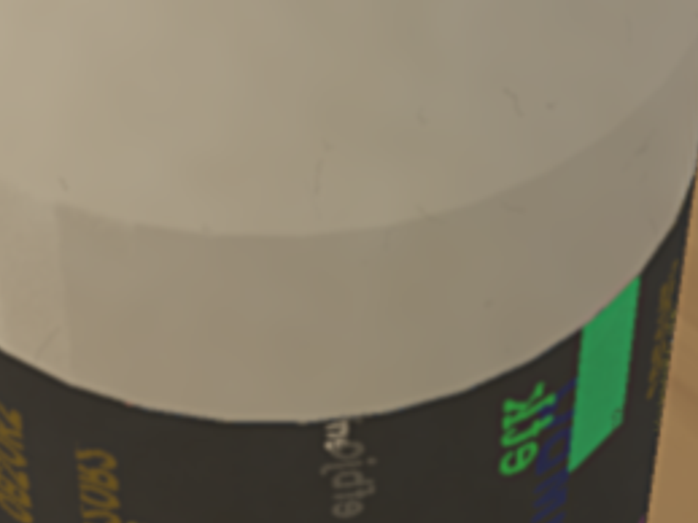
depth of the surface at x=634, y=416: 25.7 centimeters
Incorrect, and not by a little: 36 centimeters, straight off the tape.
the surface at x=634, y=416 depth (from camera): 36 centimeters
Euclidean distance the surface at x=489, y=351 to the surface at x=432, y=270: 1.8 centimeters
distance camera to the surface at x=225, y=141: 29.4 centimeters
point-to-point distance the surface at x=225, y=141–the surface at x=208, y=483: 5.1 centimeters
